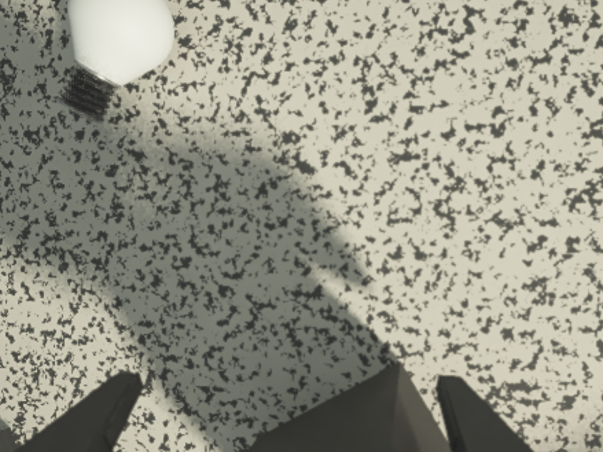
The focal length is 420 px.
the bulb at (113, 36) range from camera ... 0.111m
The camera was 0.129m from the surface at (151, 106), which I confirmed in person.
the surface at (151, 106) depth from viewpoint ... 0.129m
